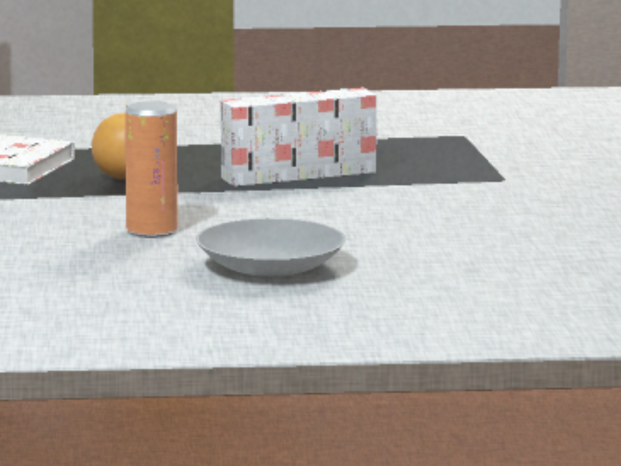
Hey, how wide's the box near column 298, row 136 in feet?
0.3 ft
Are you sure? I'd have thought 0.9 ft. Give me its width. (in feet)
0.3 ft
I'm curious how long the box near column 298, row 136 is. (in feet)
0.6 ft
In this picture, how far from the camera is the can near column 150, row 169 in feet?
8.6 ft
